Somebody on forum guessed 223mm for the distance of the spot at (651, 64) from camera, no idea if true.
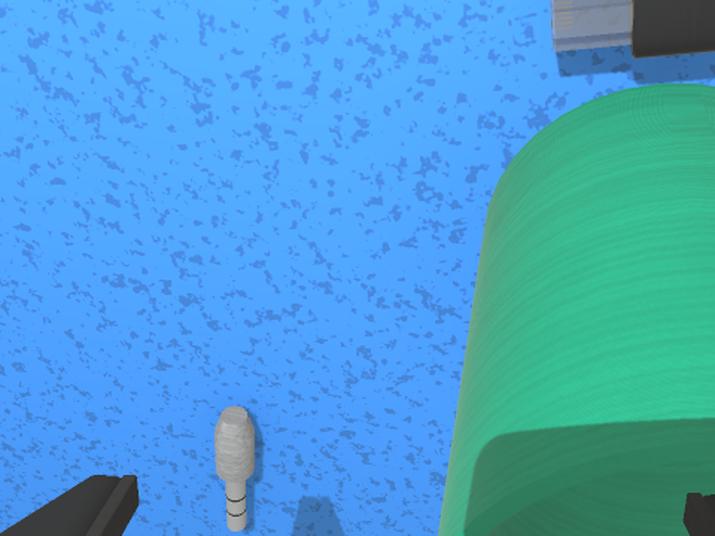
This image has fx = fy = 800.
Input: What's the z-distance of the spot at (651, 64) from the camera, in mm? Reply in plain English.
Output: It's about 161mm away.
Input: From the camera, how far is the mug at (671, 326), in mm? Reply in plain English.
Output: Looks like 102mm.
